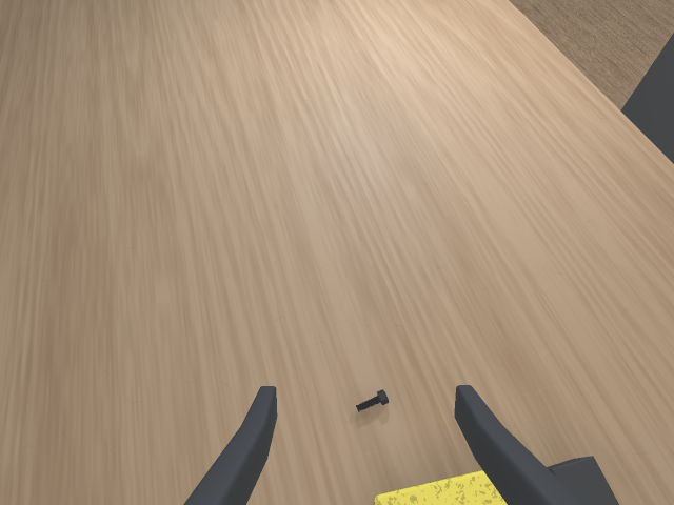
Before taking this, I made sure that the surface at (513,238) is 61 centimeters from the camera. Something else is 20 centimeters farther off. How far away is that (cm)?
81 centimeters
